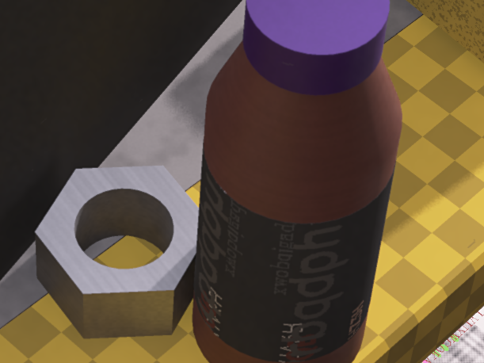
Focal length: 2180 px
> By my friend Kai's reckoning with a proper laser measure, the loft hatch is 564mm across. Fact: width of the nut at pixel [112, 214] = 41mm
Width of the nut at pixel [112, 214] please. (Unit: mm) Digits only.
41
